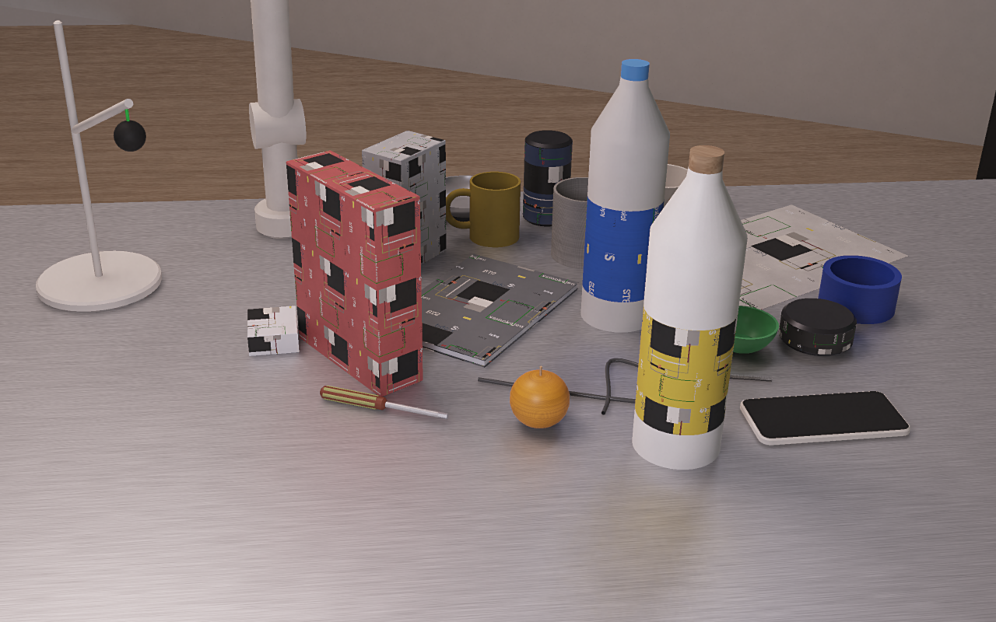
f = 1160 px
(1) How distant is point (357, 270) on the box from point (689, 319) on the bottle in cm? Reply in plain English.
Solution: ~35.1 cm
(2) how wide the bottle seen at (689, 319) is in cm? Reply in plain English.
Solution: About 8.5 cm.
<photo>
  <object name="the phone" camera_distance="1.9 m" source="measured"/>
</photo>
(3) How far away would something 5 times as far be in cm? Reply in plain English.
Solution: Going by the figure you gave, it's 950 cm.
